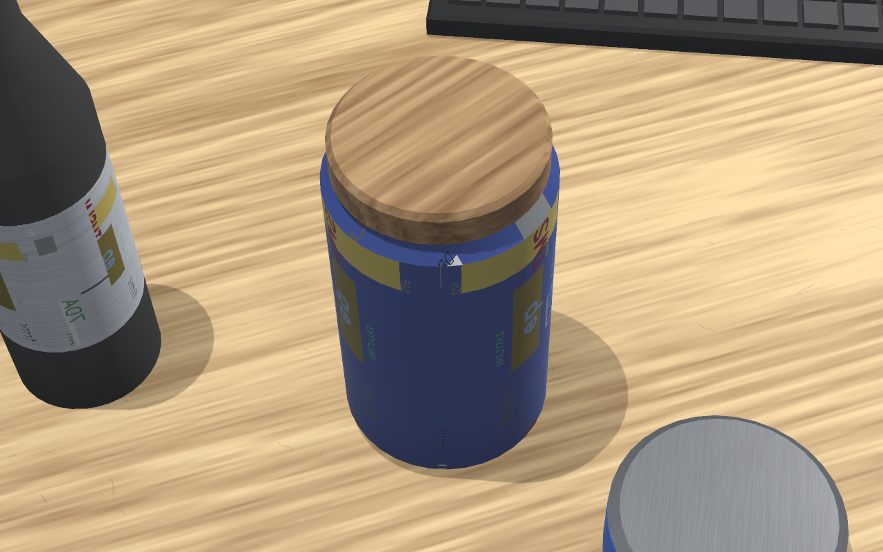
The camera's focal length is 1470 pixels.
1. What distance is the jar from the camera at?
Approximately 46.7 centimetres
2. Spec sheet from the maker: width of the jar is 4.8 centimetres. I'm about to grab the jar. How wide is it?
4.8 centimetres
